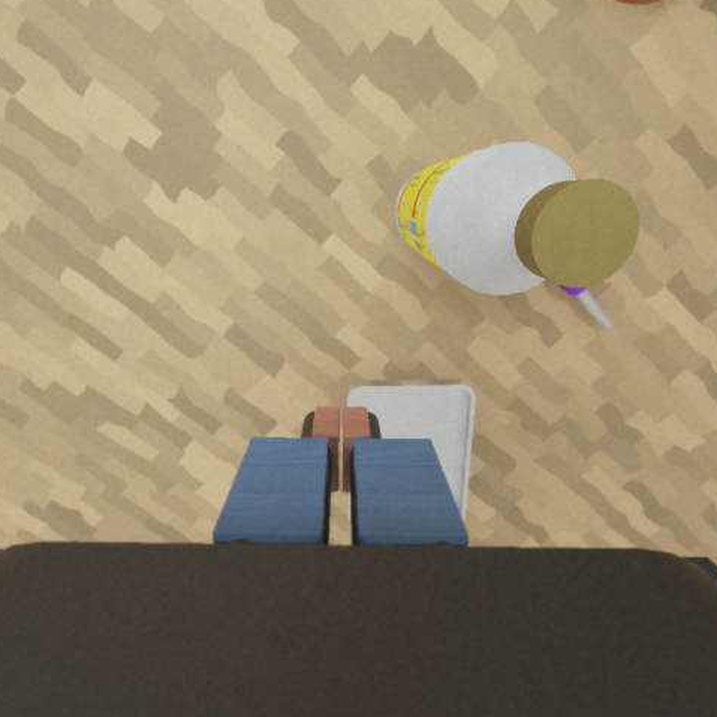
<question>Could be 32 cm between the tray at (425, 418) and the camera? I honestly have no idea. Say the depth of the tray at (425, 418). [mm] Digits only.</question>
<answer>361</answer>
